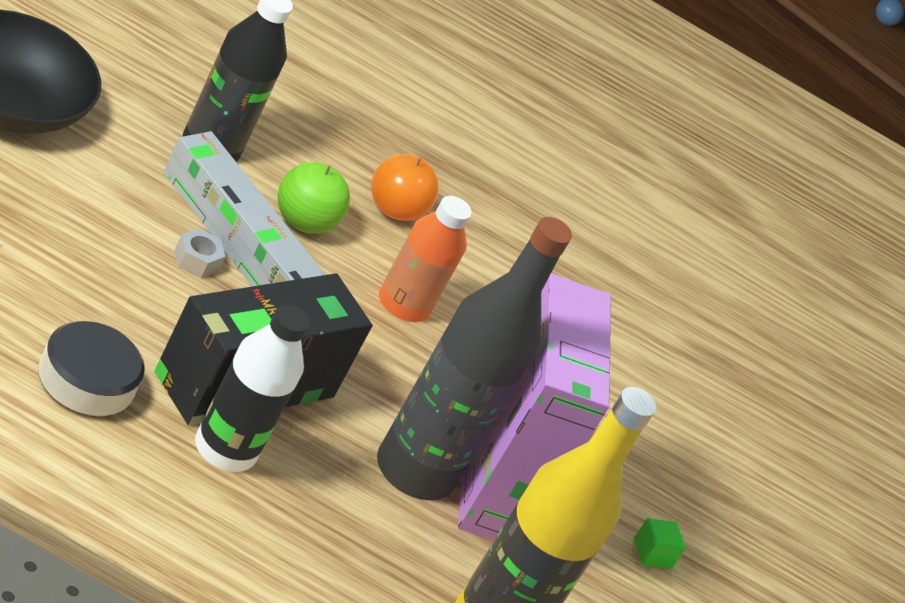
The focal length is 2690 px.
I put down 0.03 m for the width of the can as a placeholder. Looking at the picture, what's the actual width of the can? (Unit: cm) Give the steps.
Distance ~ 225.8 cm
Endpoints: (45, 349), (137, 388)
Size in pixels = sqrt((137 - 45)**2 + (388 - 349)**2) = 100 px
True size = distance * size in pixels / focal length = 225.8 * 100 / 2690 = 8.4 cm
